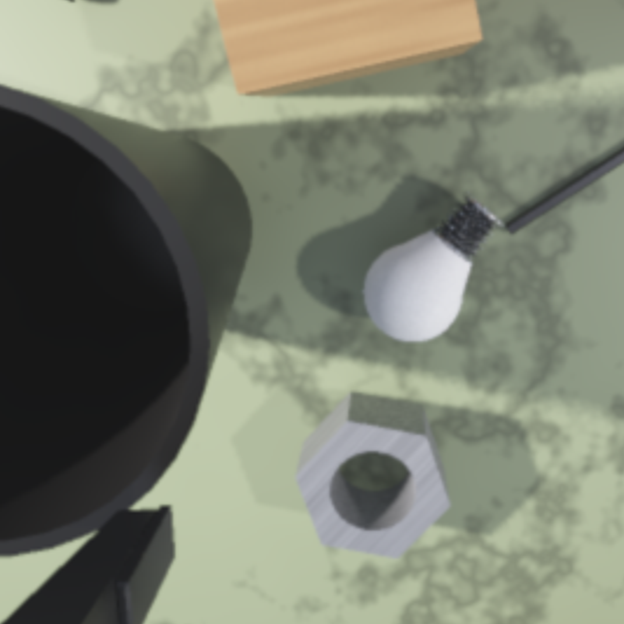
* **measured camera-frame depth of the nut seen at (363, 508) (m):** 0.212
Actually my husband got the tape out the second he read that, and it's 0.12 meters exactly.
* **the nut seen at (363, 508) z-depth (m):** 0.12
